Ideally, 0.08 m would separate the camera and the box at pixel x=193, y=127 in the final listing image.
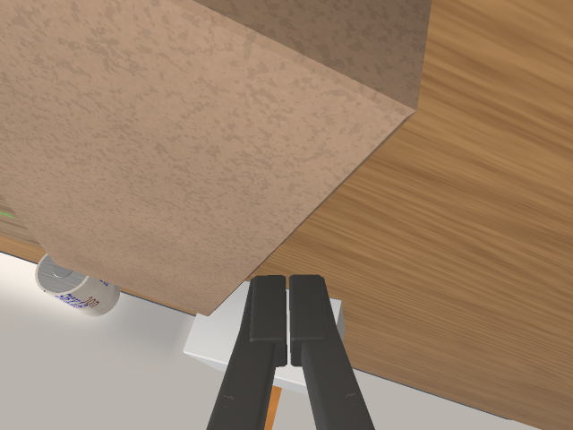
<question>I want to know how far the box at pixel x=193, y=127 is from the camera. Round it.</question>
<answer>0.06 m</answer>
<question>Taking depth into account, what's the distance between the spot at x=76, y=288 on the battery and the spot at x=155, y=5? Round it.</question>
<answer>0.23 m</answer>
